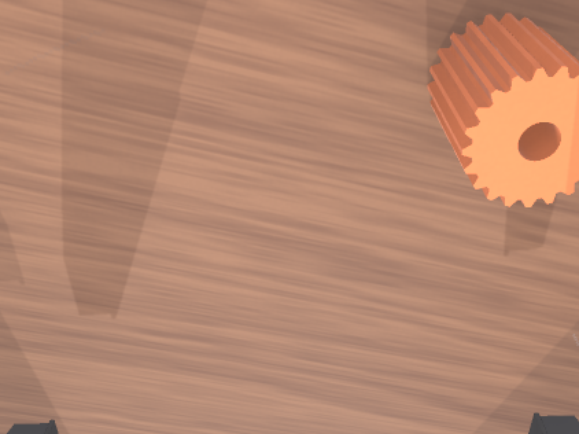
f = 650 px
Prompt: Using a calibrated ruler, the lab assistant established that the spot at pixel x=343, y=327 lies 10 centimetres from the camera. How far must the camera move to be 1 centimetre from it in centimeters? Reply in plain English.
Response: That would be 9 centimetres.

